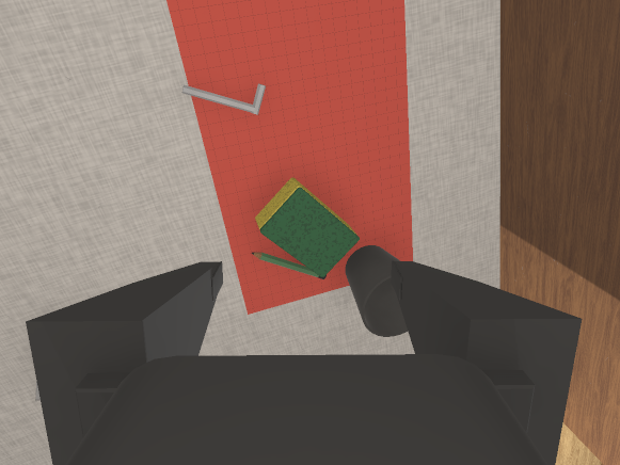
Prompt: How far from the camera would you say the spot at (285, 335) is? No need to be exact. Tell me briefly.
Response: The scene depth at the spot at (285, 335) is 57 cm.

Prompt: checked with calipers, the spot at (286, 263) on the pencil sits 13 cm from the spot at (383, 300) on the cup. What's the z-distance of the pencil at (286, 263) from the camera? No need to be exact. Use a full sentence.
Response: Seen from the camera, the pencil at (286, 263) lies at a depth of 50 cm.

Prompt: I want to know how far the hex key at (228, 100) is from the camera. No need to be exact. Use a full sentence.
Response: The camera is separated from the hex key at (228, 100) by 41 cm.

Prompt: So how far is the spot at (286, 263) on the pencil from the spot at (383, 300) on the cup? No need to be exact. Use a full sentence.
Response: In the real scene, the spot at (286, 263) on the pencil and the spot at (383, 300) on the cup are separated by 13 cm, point to point.

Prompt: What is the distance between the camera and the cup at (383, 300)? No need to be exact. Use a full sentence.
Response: The distance between the lens and the cup at (383, 300) is 53 cm.

